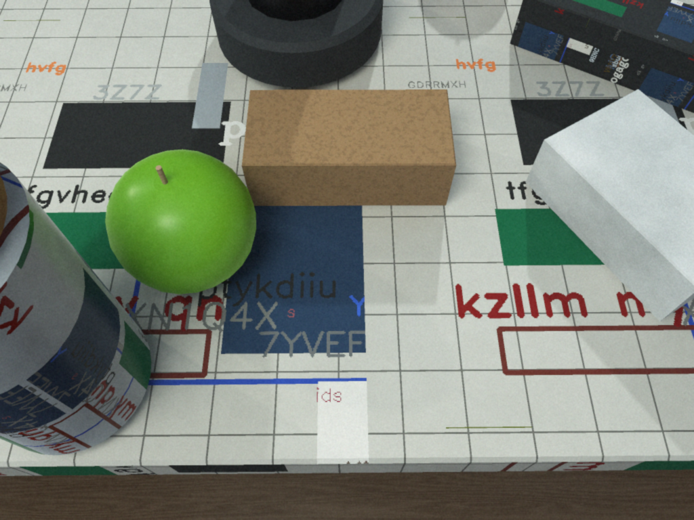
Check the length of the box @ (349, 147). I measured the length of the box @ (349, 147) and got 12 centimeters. 12 centimeters.
